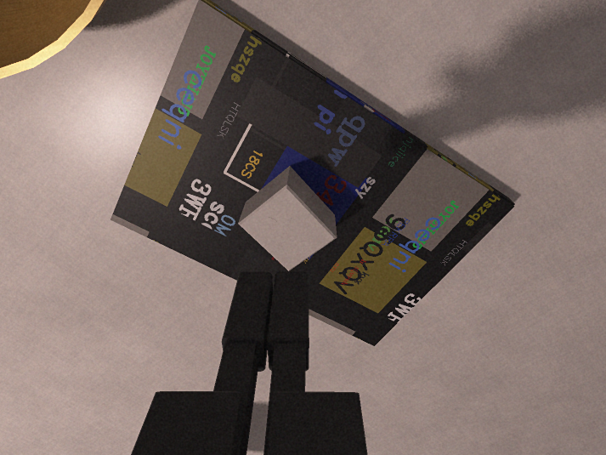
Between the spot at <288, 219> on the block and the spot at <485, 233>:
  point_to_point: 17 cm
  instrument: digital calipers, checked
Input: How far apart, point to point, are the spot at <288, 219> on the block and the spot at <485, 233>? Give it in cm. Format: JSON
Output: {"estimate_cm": 17}
